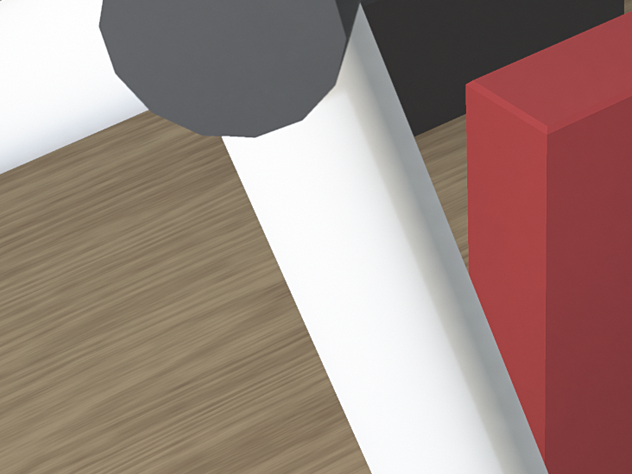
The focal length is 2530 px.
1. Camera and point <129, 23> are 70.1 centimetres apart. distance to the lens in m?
0.701 metres
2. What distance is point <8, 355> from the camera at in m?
about 2.792 metres
